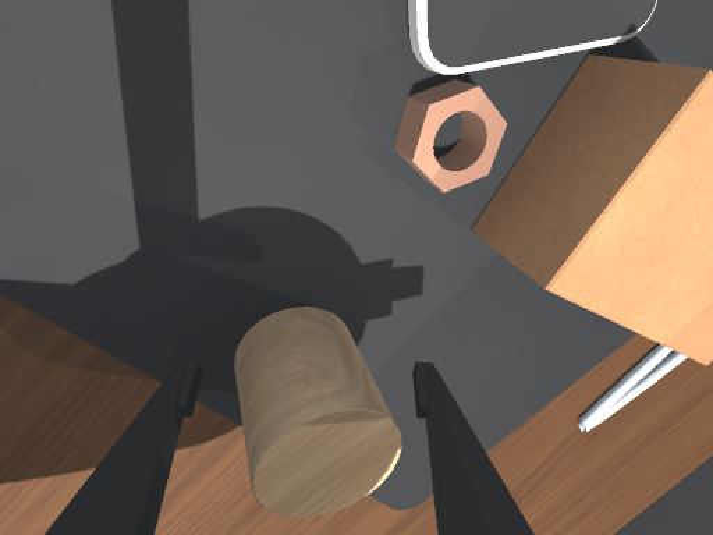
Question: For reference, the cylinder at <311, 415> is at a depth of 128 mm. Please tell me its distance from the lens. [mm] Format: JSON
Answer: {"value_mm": 128}

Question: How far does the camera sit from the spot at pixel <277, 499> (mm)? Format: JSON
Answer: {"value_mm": 140}

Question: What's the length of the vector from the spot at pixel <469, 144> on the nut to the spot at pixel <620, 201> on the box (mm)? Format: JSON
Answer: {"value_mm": 50}

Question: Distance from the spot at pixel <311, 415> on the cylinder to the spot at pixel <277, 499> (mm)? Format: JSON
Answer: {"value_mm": 34}

